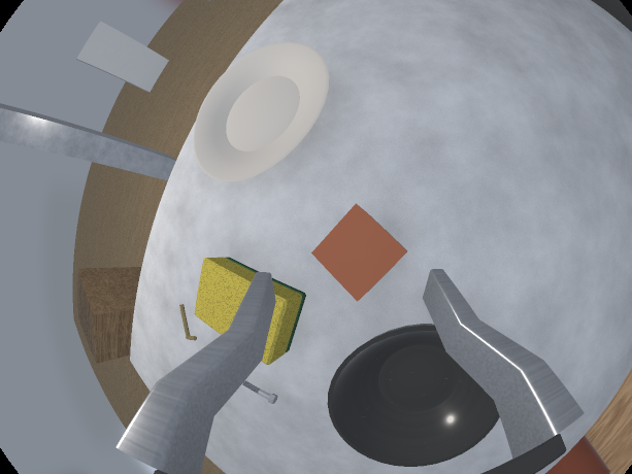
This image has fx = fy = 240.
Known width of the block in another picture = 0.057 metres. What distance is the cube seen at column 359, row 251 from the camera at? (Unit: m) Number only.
0.13

